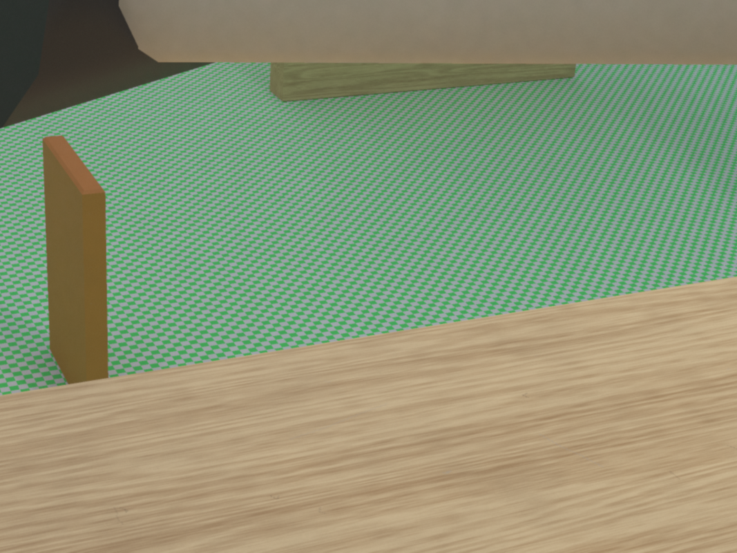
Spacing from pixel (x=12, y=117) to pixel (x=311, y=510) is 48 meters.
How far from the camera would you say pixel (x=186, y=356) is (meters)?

approximately 2.195 meters

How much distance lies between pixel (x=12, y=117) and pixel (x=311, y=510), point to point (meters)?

48 meters can't be right. It looks like about 0.251 meters.

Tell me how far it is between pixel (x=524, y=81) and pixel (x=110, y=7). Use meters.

approximately 3.377 meters

